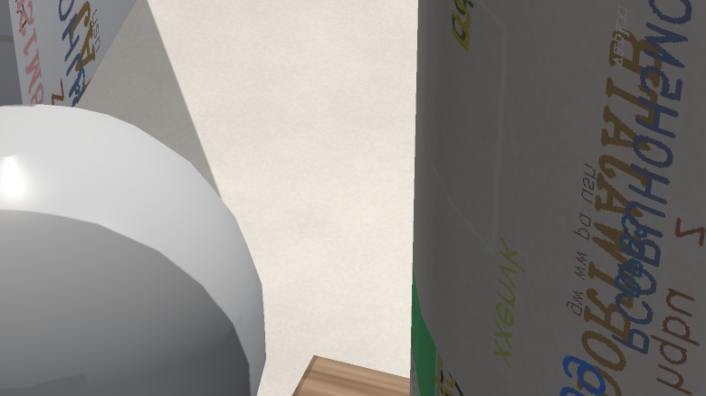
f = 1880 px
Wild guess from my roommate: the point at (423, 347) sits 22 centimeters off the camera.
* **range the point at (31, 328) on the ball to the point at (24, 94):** 11.2 centimeters
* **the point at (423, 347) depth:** 18.7 centimeters
